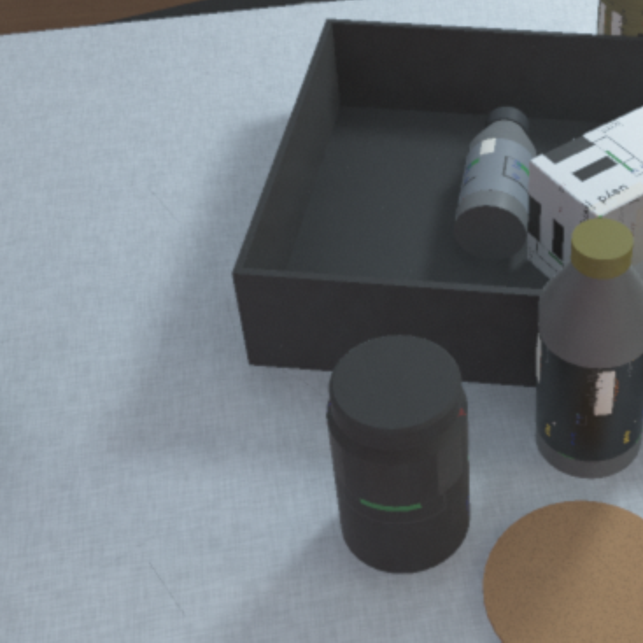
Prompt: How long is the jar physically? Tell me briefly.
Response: Around 12.3 cm long.

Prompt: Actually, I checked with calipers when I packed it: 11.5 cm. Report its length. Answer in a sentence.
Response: I'll go with the given 11.5 cm.

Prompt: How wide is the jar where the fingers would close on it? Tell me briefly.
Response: 6 cm wide.

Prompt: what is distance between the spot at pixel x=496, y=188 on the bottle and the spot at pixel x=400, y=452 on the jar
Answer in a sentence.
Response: It comes to 23.8 cm.

